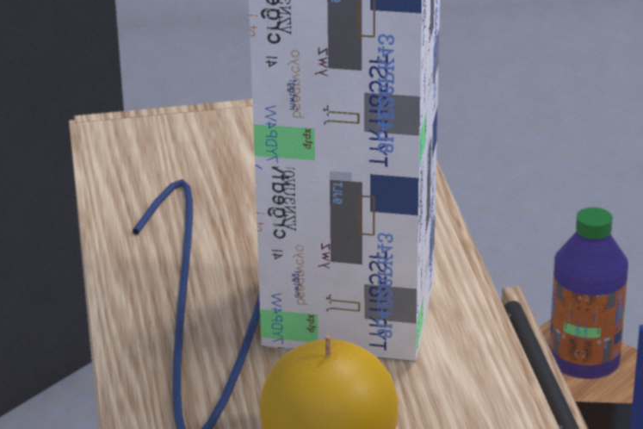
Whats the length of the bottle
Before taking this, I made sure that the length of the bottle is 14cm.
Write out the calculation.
True size = 14.0 cm, as given
So the length is 14.0 cm.
